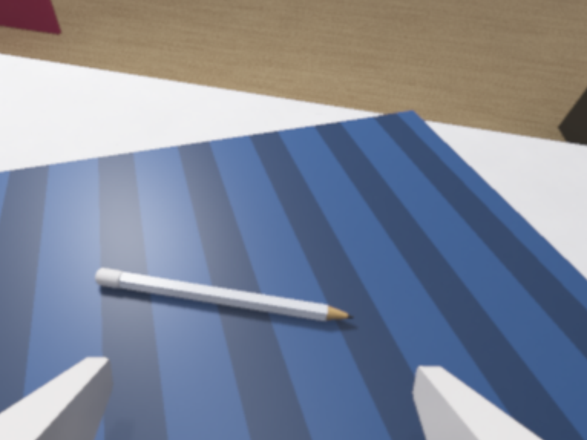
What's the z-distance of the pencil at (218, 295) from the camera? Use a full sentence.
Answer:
The camera is separated from the pencil at (218, 295) by 16.5cm.
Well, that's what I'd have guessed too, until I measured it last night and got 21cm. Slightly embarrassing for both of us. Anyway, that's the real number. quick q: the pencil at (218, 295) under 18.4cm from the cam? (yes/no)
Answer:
No.
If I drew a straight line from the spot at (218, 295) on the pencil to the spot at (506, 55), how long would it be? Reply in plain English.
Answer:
Straight-line distance, the spot at (218, 295) on the pencil to the spot at (506, 55): 314.6cm.
